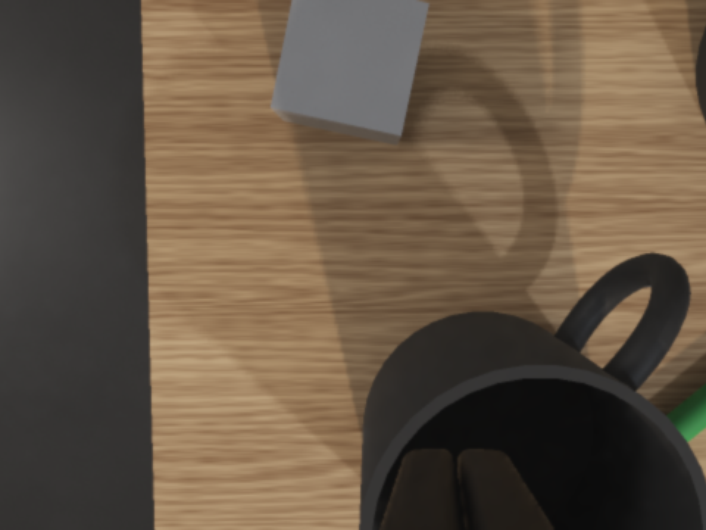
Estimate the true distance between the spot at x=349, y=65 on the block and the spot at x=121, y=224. 0.101 m
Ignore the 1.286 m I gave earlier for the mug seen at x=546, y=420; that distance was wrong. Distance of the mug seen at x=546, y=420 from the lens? 0.297 m
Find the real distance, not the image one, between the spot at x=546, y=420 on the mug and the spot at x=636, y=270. 0.076 m
